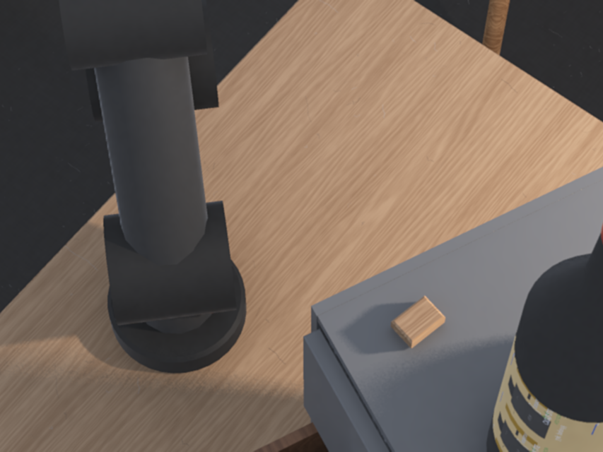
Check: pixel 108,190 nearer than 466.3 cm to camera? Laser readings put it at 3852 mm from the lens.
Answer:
Yes
